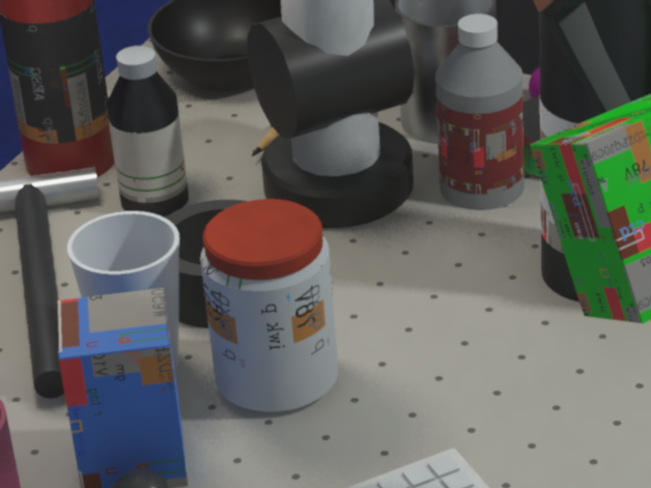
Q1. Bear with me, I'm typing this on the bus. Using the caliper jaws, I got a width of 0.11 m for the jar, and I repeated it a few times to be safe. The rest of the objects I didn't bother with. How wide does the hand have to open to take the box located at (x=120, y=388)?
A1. 0.09 m

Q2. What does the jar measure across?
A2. 0.11 m

